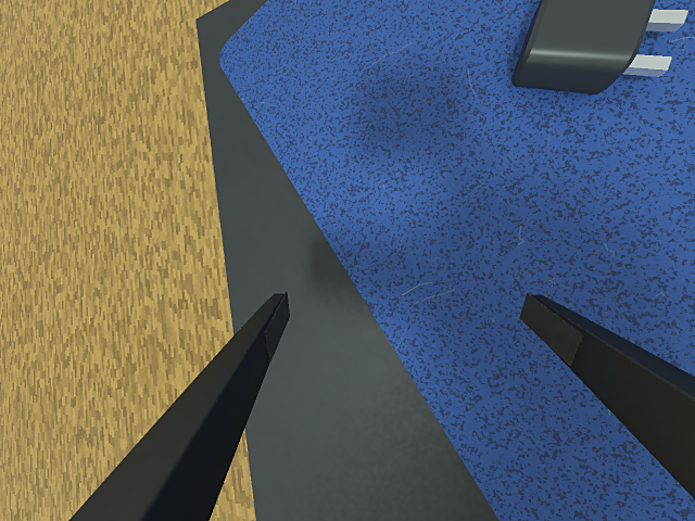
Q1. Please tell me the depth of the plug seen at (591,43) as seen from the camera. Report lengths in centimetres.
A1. 11.2

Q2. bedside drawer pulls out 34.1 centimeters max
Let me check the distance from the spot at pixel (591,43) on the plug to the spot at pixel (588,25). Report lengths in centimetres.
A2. 0.9

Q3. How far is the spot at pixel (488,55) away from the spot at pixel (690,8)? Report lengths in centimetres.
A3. 9.1

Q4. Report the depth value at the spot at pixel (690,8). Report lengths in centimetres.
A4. 12.3

